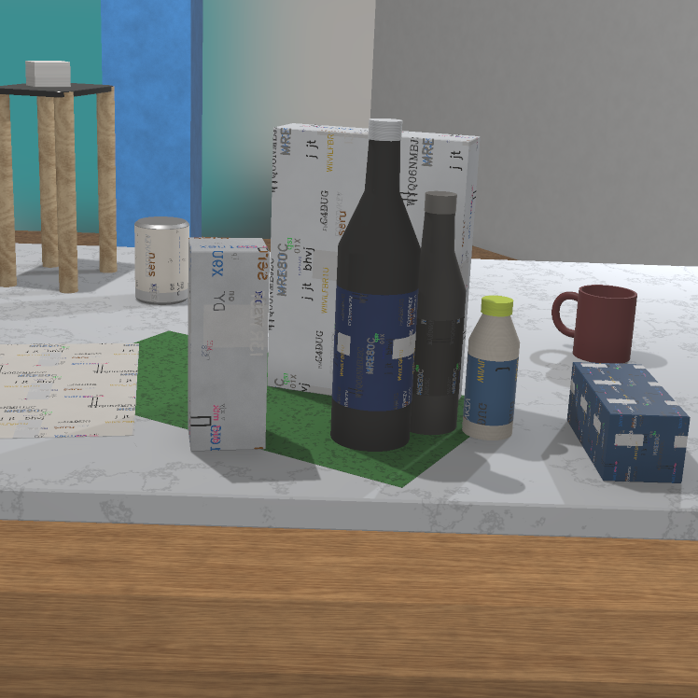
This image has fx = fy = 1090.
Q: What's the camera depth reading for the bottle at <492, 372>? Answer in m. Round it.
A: 1.03
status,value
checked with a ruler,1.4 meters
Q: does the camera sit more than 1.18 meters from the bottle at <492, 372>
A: Yep
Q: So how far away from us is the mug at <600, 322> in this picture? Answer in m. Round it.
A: 1.75
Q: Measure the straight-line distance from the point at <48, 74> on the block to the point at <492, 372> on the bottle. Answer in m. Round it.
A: 1.11
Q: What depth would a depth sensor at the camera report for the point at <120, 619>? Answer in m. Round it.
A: 2.86
